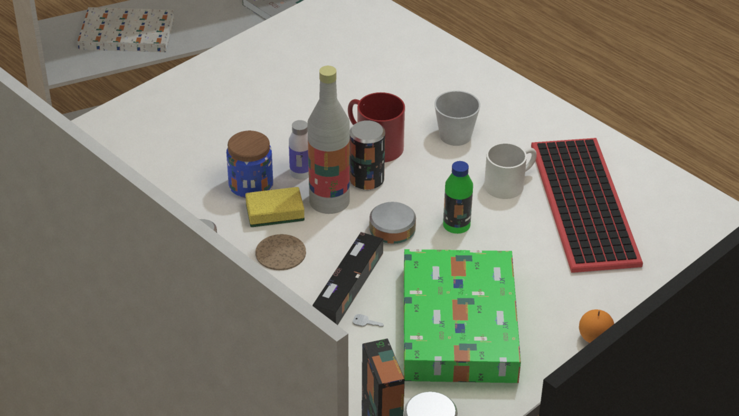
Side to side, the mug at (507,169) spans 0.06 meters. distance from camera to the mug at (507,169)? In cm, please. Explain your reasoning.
Actual span ≈ 6.0 cm (as stated)
Edge pixels: (485, 166), (524, 175)
Apparent span = √((524 - 485)² + (175 - 166)²) = 40 px
Focal length ≈ 1500 px
Depth = focal length × actual span / apparent span = 1500 × 6.0 / 40 = 225.0 cm
